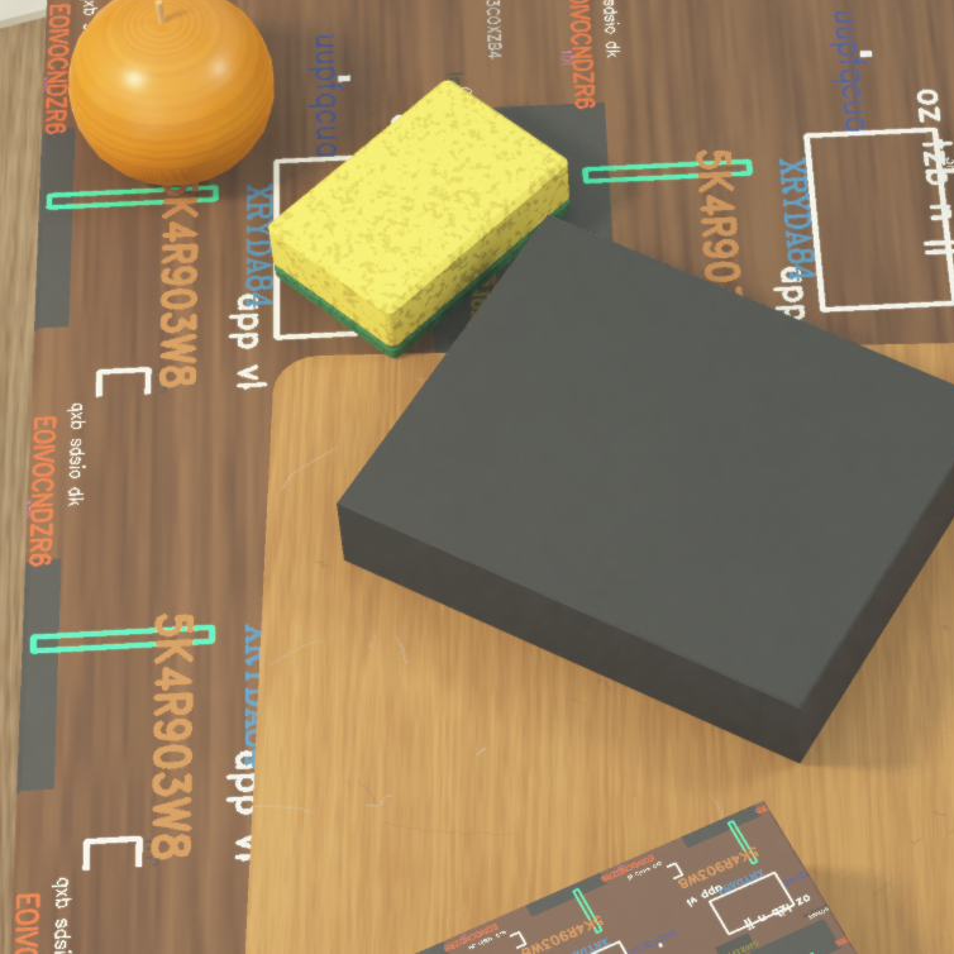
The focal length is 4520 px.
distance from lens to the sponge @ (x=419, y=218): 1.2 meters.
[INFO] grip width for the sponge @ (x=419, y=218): 0.05 meters.
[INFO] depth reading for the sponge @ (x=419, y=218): 1.2 meters.
